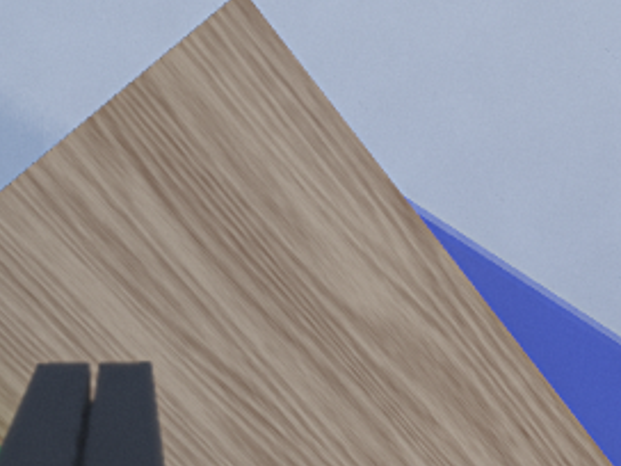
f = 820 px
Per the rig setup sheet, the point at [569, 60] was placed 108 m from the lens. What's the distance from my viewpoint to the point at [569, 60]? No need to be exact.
About 108 cm, going by the photo. Is 108 m a typo?

